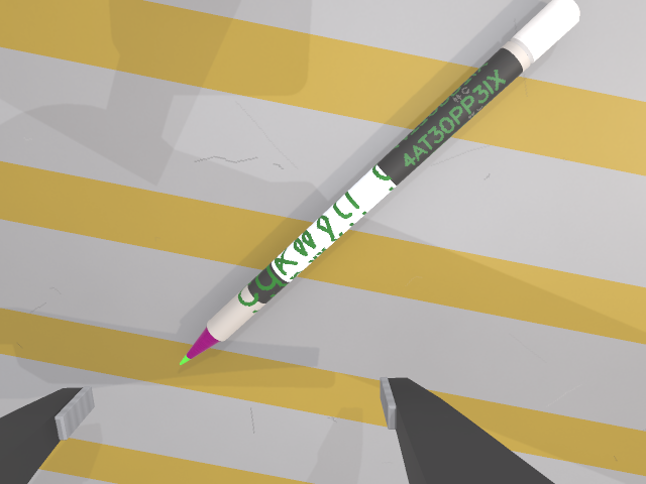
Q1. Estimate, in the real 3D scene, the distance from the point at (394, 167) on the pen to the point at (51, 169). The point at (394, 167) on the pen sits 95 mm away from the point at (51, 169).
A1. 95 mm.

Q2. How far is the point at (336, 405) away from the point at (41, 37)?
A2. Approx. 135 mm.

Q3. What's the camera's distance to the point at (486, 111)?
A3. Approx. 107 mm.

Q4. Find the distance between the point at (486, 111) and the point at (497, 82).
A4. Approx. 10 mm.

